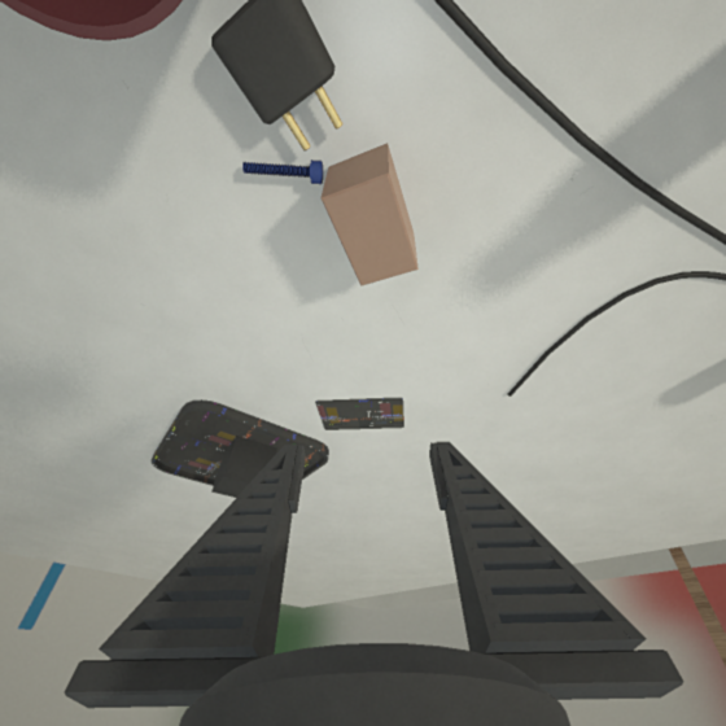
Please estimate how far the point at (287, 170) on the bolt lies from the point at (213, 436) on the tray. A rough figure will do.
about 31 centimeters
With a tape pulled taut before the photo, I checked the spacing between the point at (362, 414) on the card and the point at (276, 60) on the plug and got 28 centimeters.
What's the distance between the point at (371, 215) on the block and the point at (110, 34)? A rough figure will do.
about 10 centimeters
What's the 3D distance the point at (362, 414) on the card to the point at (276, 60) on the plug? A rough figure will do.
28 centimeters
